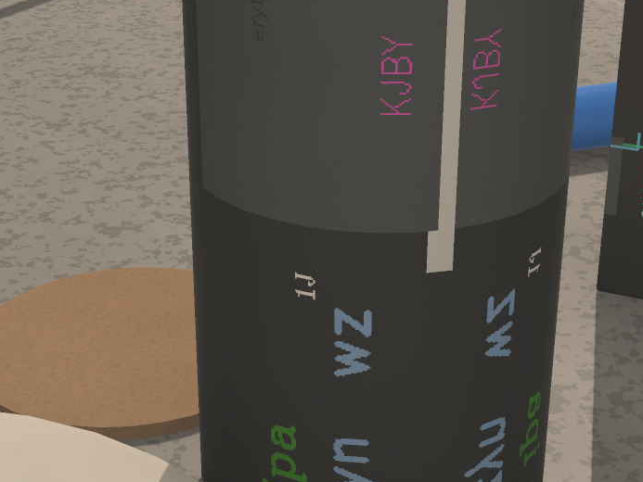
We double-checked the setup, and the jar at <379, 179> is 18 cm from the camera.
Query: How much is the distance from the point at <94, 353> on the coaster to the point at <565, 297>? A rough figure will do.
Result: 11 cm.
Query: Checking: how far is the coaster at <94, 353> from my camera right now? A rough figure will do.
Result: 28 cm.
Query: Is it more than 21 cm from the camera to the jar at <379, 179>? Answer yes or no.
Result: No.
